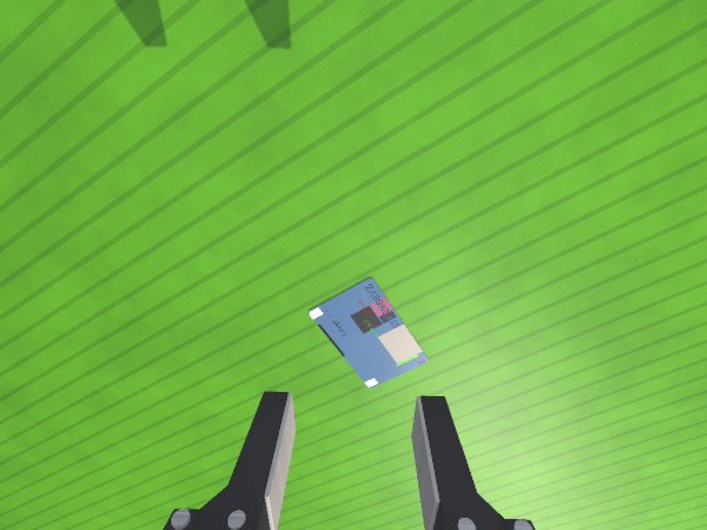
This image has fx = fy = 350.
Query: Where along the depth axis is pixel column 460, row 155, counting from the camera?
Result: 20.4 cm.
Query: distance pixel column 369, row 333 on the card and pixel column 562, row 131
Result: 17.5 cm.
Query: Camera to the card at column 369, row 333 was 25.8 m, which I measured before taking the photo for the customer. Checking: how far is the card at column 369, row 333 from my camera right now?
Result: About 25.8 cm, going by the photo. Is 25.8 m a typo?
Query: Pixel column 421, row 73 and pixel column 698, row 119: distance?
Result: 15.5 cm.
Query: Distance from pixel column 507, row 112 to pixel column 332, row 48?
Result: 10.1 cm.
